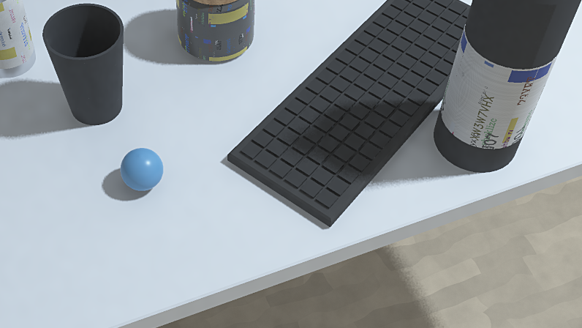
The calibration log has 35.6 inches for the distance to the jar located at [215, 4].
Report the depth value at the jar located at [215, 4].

35.6 inches

